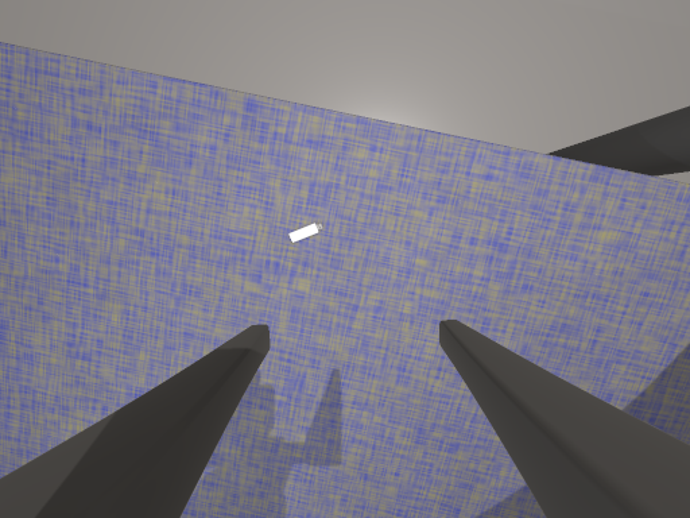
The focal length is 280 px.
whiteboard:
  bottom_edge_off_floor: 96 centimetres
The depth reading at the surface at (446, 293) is 39 centimetres.
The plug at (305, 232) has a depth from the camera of 38 centimetres.
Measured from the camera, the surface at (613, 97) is 115 centimetres away.
